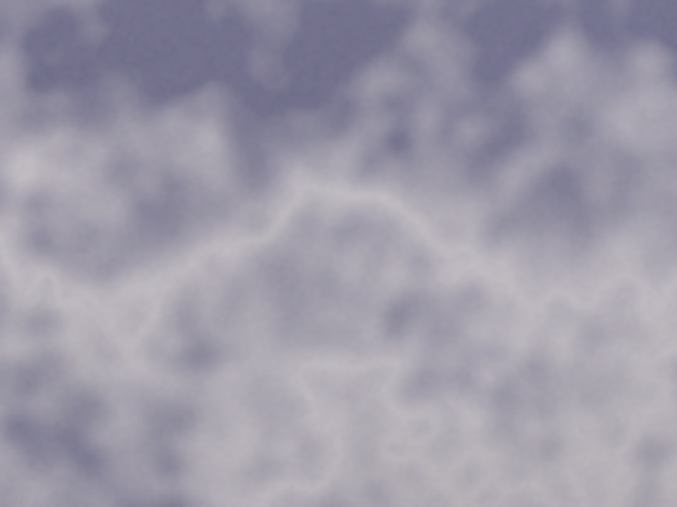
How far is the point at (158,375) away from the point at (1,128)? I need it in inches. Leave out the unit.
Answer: 1.4
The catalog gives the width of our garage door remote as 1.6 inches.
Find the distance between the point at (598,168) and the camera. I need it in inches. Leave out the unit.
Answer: 6.5
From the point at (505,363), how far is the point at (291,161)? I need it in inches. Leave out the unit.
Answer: 1.4
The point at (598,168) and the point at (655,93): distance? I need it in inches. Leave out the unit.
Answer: 0.4
